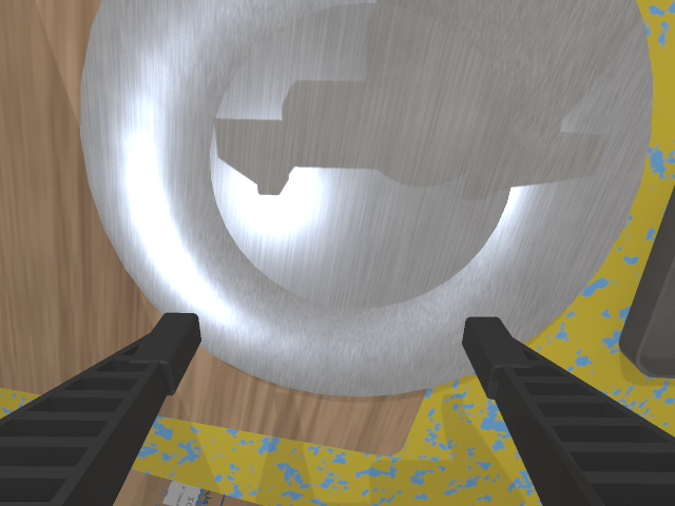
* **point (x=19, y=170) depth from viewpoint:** 0.206 metres
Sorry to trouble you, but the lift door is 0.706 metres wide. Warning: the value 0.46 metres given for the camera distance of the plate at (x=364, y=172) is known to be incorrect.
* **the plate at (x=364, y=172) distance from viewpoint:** 0.201 metres
